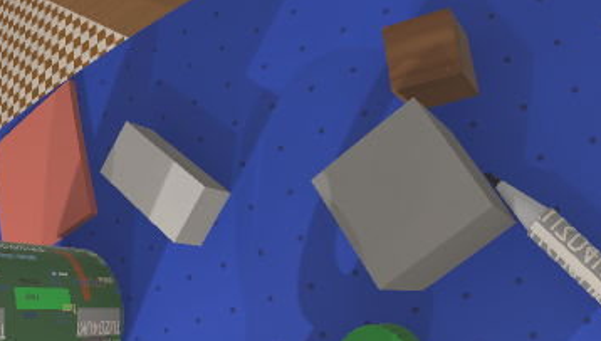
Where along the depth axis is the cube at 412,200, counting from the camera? 19 centimetres
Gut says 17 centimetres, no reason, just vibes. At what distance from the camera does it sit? 19 centimetres
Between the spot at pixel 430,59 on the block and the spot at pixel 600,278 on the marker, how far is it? 10 centimetres
